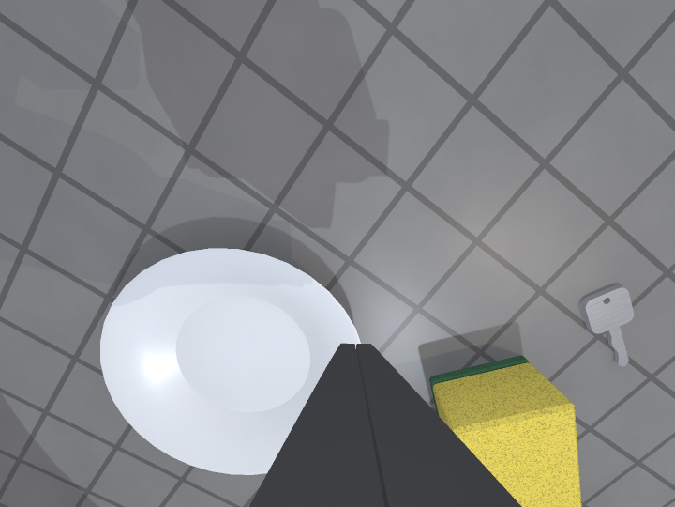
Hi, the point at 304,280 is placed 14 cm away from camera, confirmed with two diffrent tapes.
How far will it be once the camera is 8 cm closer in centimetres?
6 cm
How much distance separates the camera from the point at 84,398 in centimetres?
18.2 cm
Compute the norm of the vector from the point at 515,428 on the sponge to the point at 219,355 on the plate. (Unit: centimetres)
16.3 cm
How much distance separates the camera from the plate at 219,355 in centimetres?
16.9 cm
